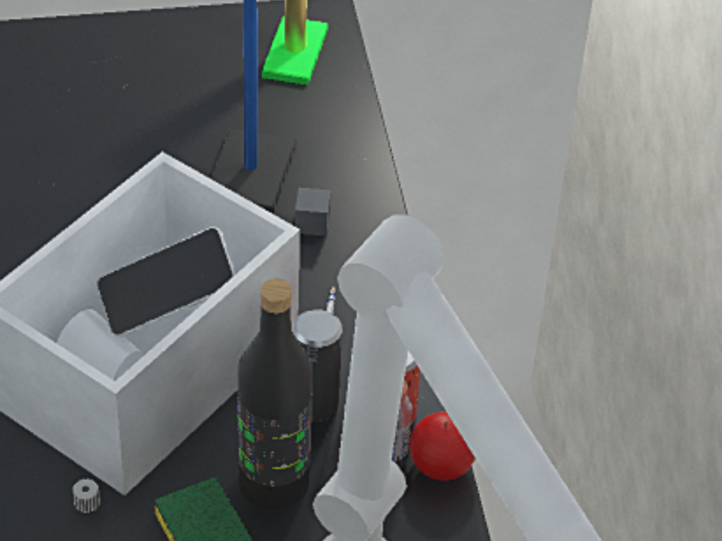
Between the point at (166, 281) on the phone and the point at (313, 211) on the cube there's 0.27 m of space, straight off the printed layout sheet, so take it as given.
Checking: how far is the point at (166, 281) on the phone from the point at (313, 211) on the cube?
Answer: 0.27 m
